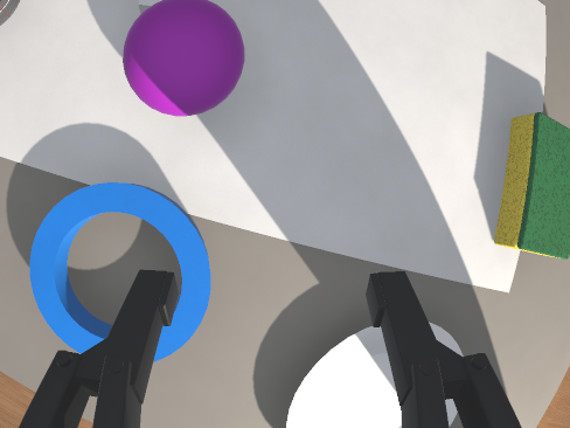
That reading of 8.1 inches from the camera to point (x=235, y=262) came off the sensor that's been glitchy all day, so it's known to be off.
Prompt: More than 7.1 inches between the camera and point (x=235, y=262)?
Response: Yes.

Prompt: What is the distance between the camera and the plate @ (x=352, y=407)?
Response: ~10.3 inches.

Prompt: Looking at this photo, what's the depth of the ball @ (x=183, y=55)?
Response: ~6.3 inches.

